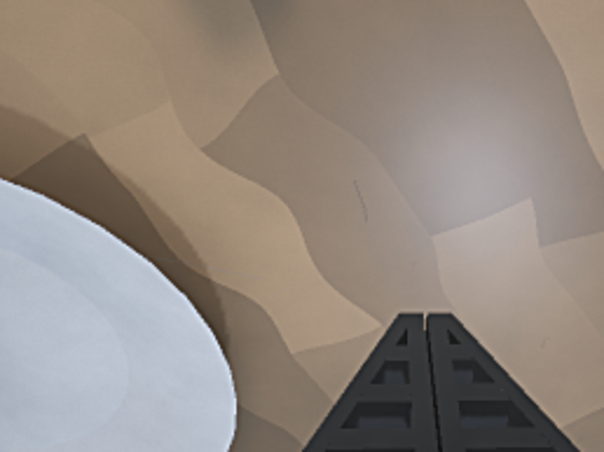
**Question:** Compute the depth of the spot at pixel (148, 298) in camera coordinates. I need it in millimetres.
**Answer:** About 274 mm

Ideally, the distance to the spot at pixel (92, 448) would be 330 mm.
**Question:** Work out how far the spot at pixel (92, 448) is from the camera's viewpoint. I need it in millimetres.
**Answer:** About 358 mm

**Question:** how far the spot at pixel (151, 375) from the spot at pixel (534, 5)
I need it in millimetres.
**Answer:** About 228 mm

